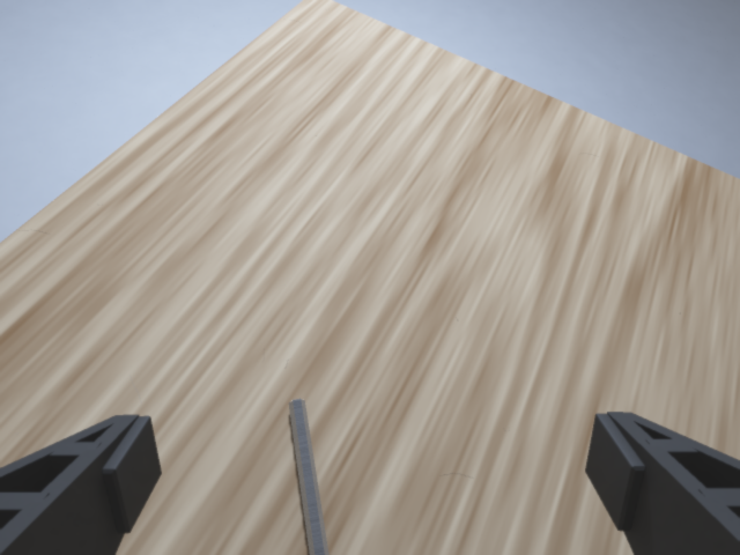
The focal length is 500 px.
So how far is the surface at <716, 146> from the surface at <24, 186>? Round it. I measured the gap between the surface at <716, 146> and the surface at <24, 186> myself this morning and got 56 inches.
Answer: 56 inches
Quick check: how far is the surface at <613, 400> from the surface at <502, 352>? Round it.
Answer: Straight line: 2 inches.
